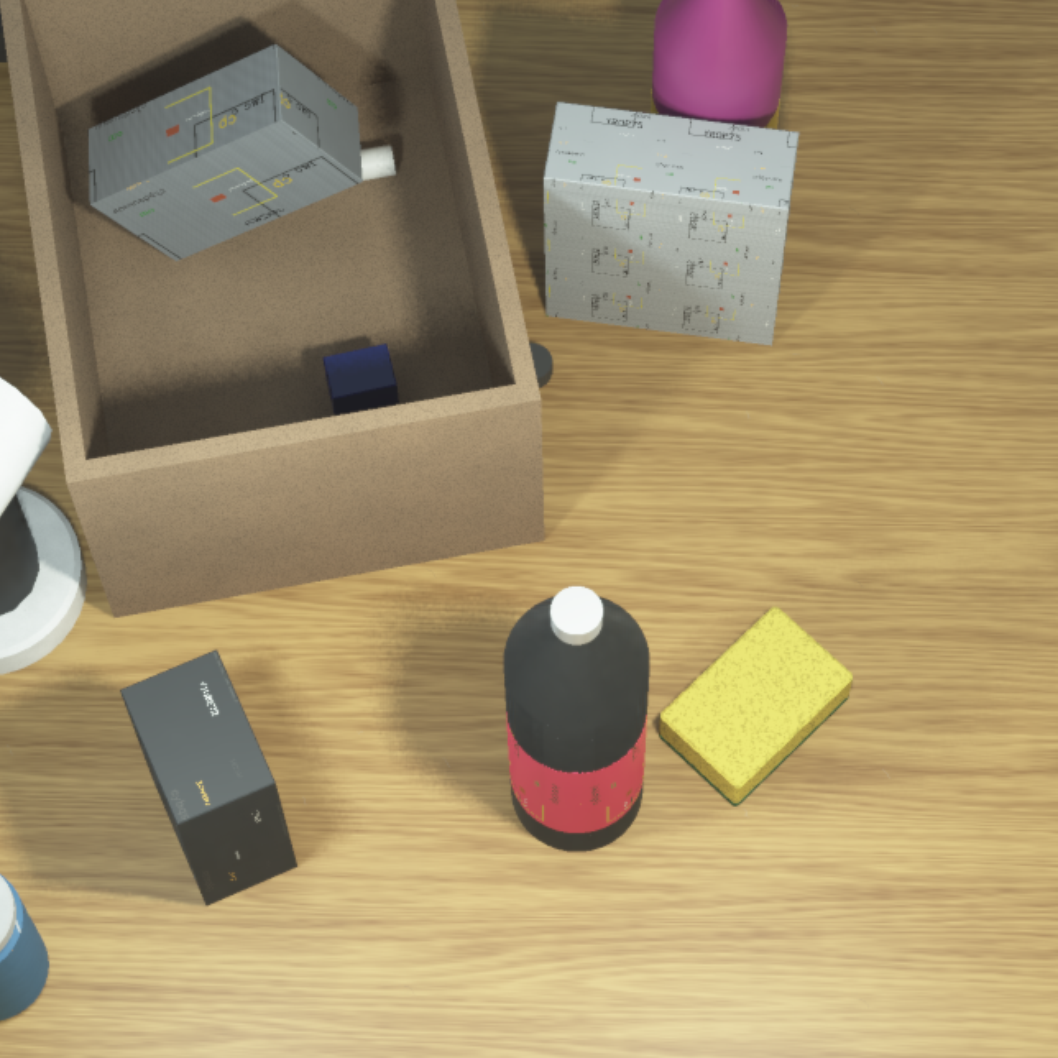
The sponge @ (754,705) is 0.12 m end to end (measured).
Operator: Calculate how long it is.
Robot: 0.12 m
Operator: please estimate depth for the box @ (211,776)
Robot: 1.93 m
